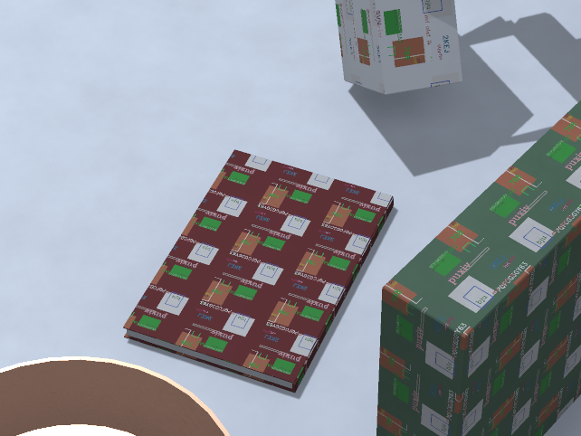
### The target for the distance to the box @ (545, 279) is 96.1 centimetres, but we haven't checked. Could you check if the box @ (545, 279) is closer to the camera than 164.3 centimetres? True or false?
True.

